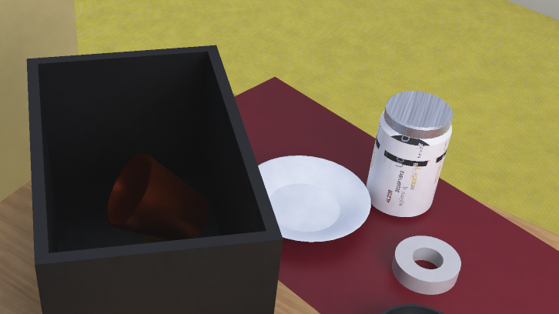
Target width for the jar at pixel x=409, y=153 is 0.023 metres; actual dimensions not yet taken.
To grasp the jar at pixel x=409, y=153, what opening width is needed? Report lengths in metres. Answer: 0.074 metres
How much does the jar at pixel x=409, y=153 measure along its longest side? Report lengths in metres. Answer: 0.14 metres
